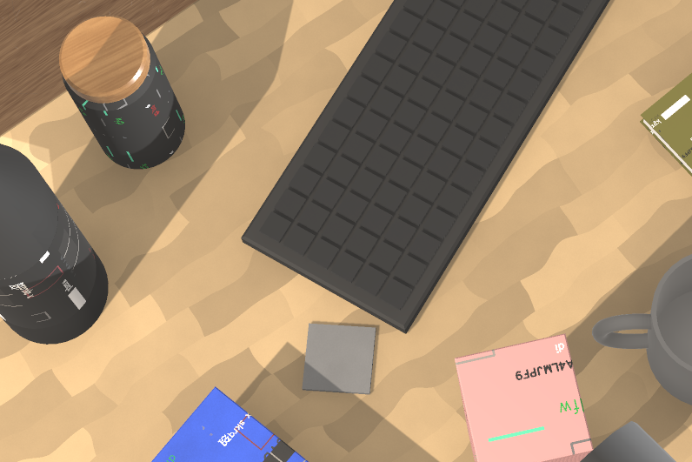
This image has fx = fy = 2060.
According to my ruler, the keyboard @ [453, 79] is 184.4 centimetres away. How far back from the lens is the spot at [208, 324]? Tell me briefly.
Depth: 181.8 centimetres.
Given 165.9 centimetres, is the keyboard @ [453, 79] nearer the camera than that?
No.
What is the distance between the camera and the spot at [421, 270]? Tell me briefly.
Depth: 179.1 centimetres.
